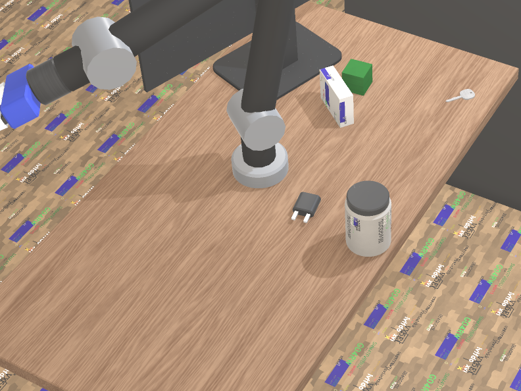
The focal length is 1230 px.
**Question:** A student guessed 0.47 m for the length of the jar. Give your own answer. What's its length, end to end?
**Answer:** 0.13 m

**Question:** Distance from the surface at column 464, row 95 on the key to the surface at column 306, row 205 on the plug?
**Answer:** 0.42 m

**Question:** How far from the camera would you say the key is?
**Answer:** 2.36 m

